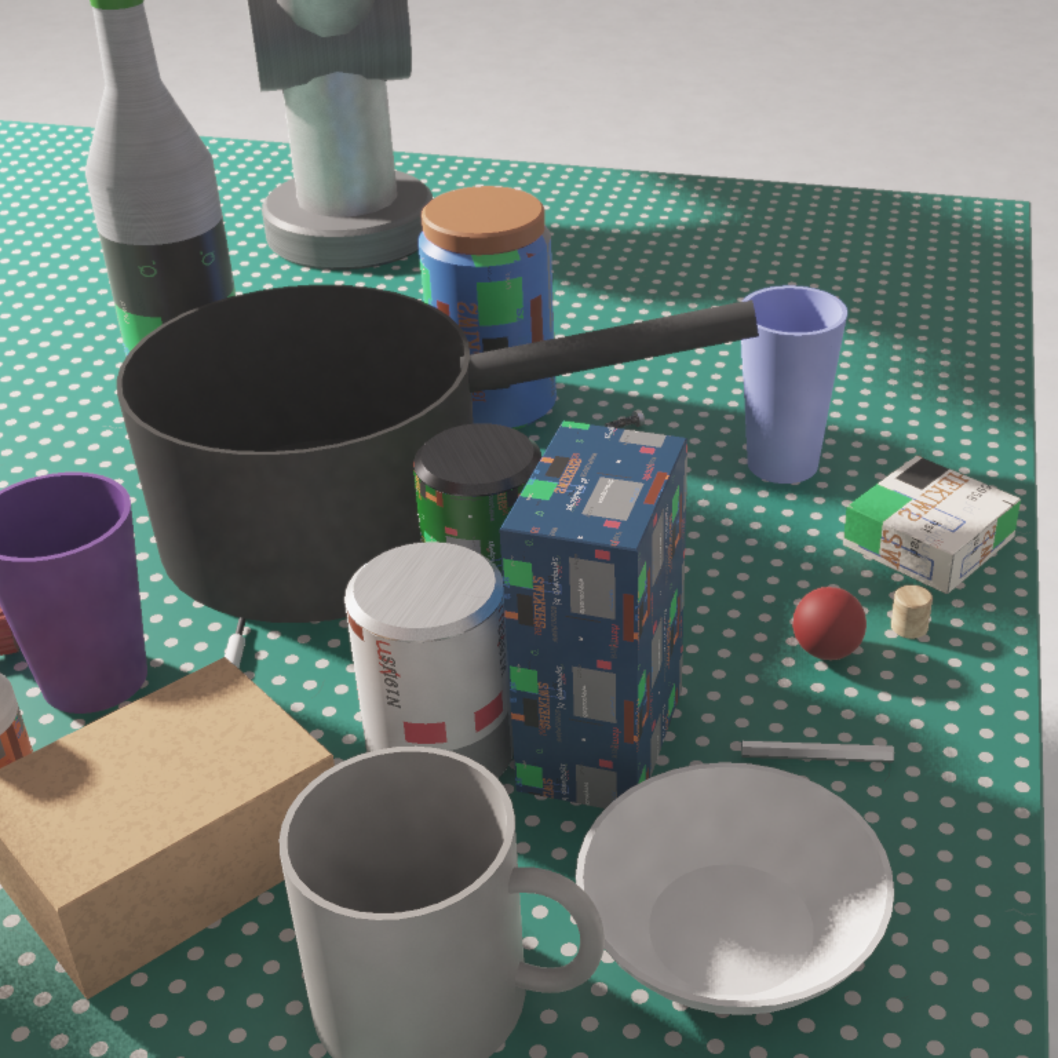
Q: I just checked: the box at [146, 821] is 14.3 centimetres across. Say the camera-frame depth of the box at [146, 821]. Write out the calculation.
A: Physical size = 14.3 cm (your figure)
Opposite edges: (13, 900), (299, 726)
Apparent size = √((299 − 13)² + (900 − 726)²) = 335 px
Focal length ≈ 1490 px
Distance = focal length × physical size ÷ apparent size = 1490 × 14.3 ÷ 335 = 63.6 cm
